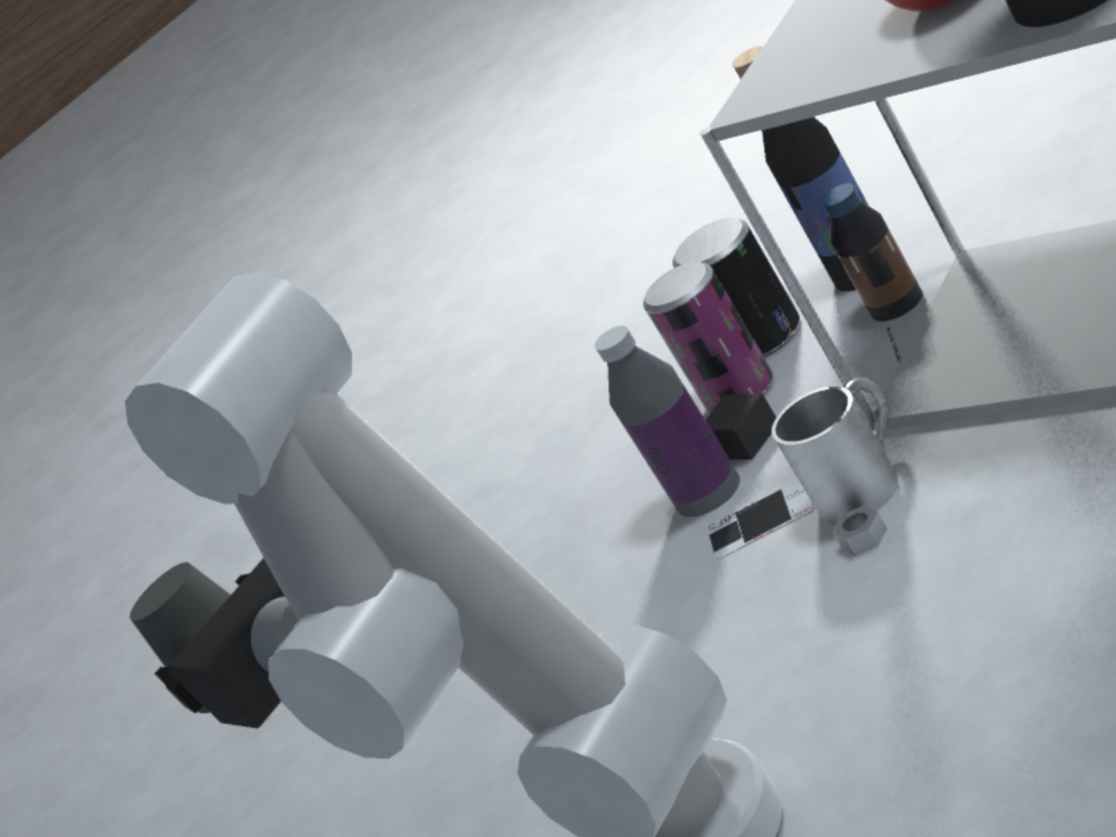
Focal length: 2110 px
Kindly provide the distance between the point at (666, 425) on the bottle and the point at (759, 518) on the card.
About 0.1 metres
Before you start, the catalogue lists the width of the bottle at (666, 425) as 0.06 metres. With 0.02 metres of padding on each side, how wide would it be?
0.1 metres
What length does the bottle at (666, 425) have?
About 0.18 metres
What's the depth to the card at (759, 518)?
About 1.72 metres
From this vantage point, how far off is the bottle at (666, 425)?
About 1.73 metres
